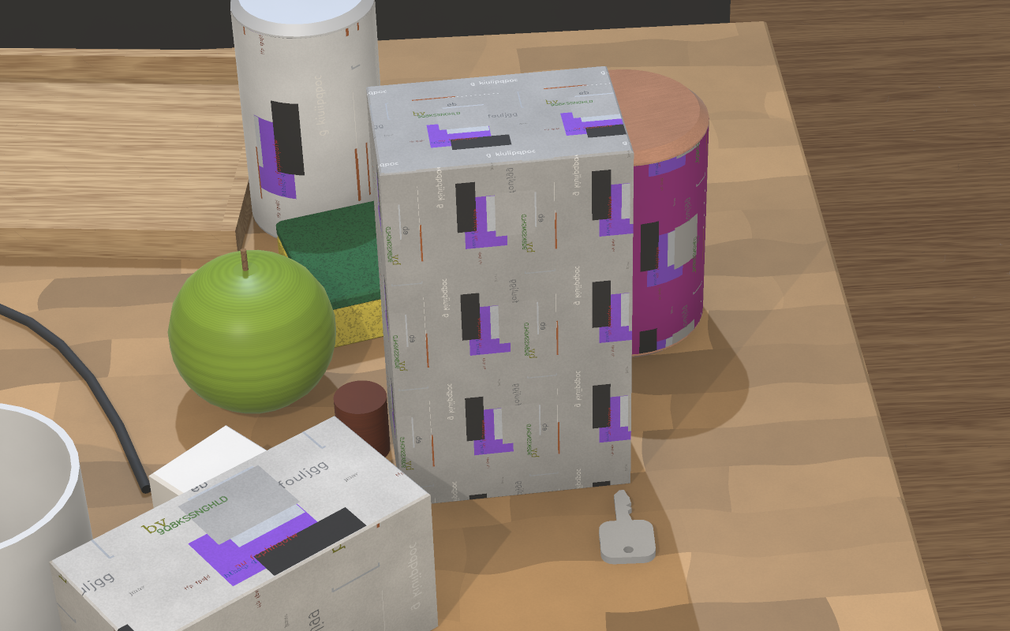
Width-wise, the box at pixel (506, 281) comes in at 98 millimetres.
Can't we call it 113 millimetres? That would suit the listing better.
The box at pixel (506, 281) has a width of 98 millimetres.
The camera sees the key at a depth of 954 millimetres.
